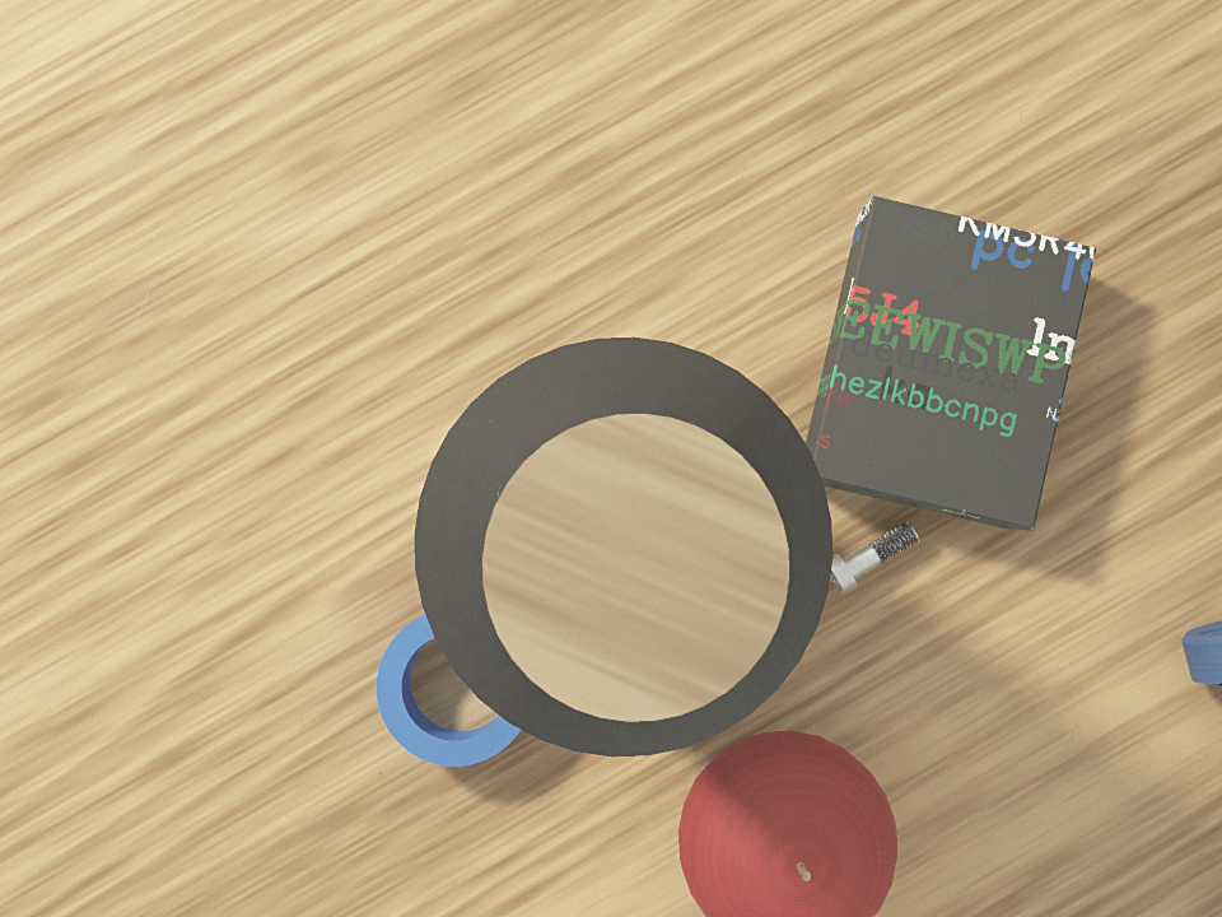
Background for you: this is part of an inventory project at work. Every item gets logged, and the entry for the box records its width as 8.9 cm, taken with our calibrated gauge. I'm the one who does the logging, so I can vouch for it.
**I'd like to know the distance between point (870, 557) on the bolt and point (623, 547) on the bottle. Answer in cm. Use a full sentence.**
The 3D distance between point (870, 557) on the bolt and point (623, 547) on the bottle comes to 37.9 centimeters.

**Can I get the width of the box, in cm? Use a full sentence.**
Width-wise, the box comes in at 8.9 centimeters.

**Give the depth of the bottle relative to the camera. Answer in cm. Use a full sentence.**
The bottle sits 16.9 centimeters from the camera.

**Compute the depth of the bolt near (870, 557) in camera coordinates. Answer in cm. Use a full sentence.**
In camera coordinates, the bolt near (870, 557) has a depth of 53.4 centimeters.

